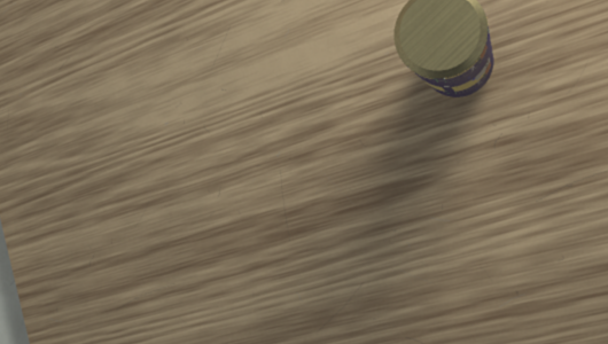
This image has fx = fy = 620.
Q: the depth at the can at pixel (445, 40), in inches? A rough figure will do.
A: approx. 14 in
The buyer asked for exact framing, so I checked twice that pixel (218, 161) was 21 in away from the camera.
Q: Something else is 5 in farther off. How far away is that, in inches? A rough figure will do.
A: 26 in
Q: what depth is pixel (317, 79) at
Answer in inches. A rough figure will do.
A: approx. 20 in
